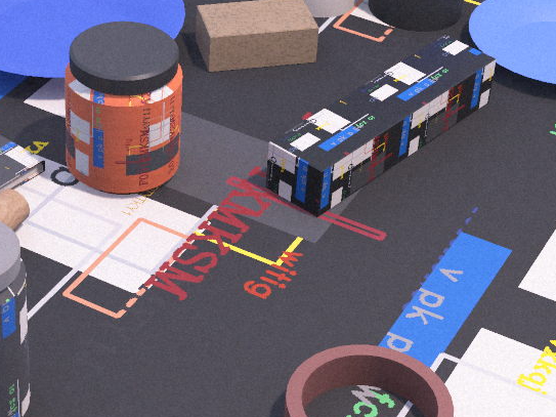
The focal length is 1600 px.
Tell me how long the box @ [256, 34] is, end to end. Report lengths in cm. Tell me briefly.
It's 9.4 cm long.

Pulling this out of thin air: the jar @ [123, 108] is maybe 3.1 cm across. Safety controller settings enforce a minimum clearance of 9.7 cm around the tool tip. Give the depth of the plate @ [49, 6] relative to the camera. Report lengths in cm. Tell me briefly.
Depth: 127.1 cm.

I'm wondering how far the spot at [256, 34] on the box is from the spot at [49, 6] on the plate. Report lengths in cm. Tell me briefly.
Roughly 17.9 cm.

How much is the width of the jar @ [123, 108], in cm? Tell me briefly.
About 7.6 cm across.

